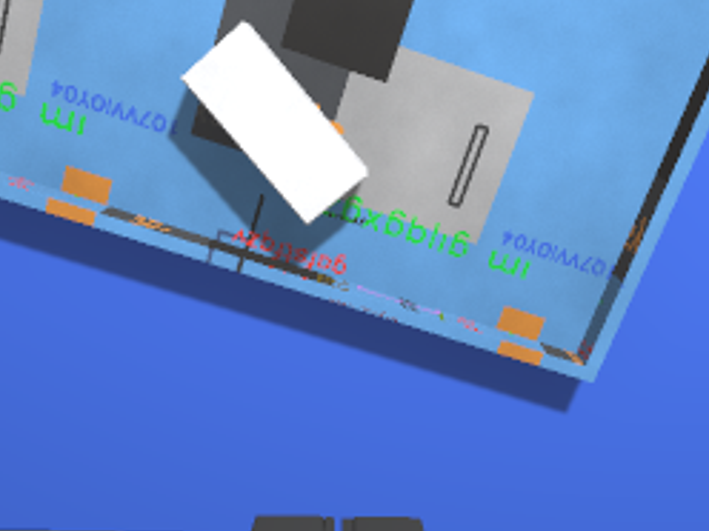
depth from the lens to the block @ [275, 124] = 308mm
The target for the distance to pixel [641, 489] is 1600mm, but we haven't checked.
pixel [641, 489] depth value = 376mm
